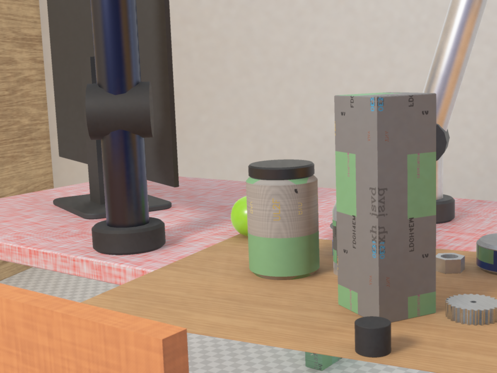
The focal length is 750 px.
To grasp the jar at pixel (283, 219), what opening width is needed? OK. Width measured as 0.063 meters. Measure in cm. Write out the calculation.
True span: about 6.3 cm, as given
So the width is 6.3 cm.
